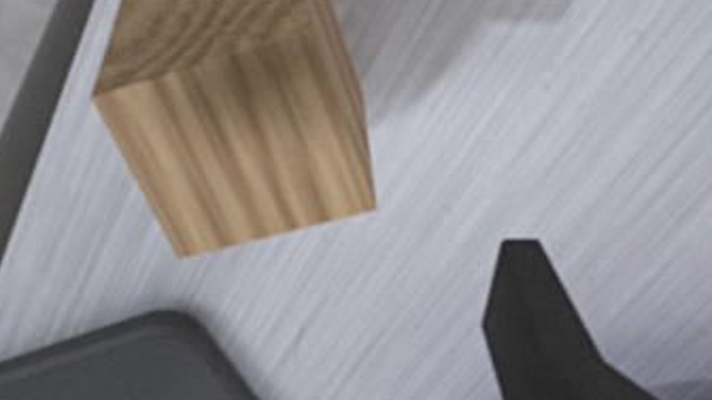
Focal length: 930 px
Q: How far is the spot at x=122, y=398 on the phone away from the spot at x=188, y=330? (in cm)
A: 2.9 cm
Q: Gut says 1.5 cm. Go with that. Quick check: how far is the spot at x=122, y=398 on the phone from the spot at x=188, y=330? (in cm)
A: 2.9 cm
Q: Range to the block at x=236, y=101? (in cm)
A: 14.1 cm
